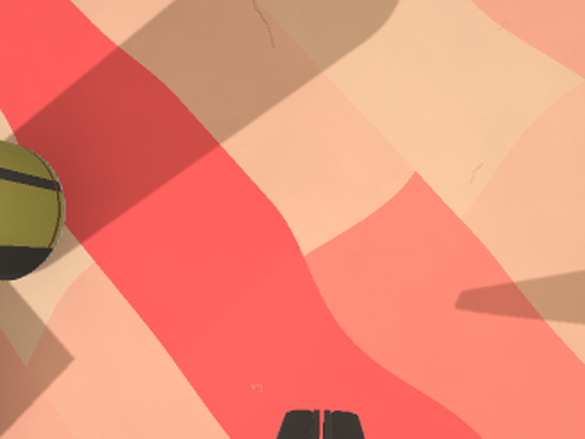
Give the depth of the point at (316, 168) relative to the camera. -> 17 cm.
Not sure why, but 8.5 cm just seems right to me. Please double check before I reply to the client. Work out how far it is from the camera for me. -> 17 cm.
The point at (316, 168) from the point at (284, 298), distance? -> 4.8 cm.
